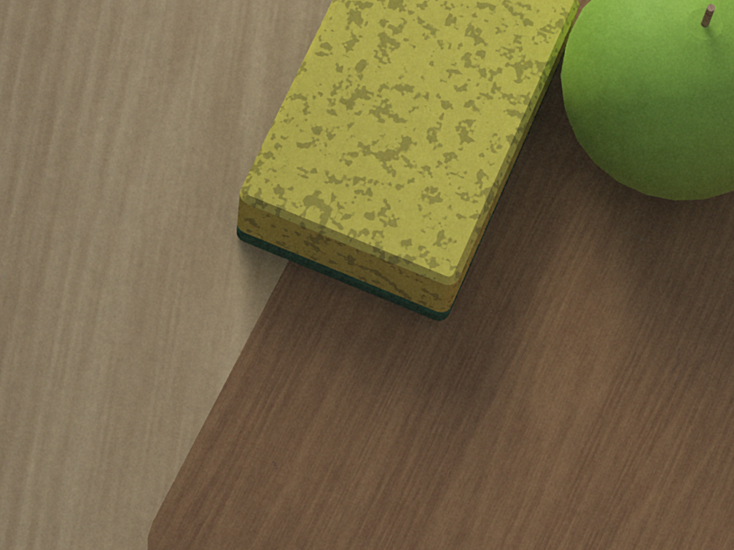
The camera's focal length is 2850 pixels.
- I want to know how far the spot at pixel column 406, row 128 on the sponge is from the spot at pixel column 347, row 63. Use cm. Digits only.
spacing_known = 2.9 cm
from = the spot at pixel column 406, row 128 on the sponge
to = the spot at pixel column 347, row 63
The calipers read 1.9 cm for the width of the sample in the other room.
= 2.9
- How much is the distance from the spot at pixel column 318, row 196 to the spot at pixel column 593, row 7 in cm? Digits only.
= 10.5
